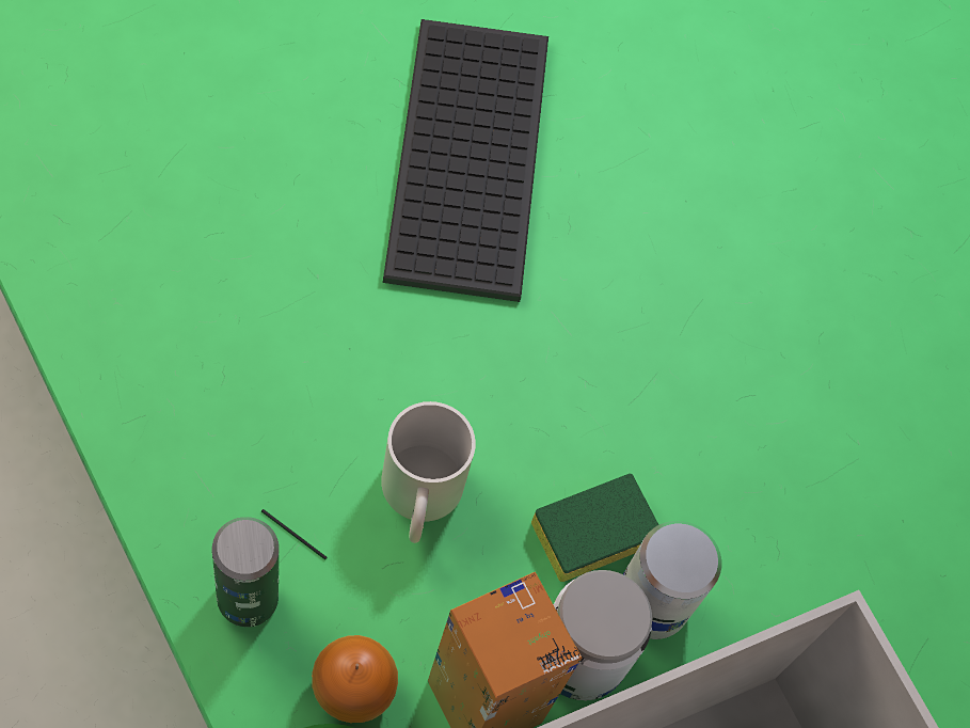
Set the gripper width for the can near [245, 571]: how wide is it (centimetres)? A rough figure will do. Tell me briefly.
About 5 cm.
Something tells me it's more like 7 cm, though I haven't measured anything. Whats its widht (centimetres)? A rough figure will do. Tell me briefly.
About 5 cm across.
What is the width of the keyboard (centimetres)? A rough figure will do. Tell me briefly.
Probably around 13 cm.
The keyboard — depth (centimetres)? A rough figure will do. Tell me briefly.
Looks like 162 cm.
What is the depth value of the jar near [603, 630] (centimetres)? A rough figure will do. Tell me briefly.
Around 131 cm.
